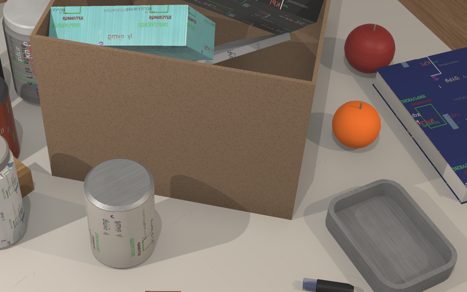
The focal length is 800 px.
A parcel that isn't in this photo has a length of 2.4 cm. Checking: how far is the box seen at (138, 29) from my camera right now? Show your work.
Actual span ≈ 17.9 cm
Edges: (49, 24), (214, 33)
Span in pixels = sqrt((214 - 49)^2 + (33 - 24)^2) = 165 px
Depth = focal length * actual span / span in pixels = 800 * 17.9 / 165 = 86.8 cm
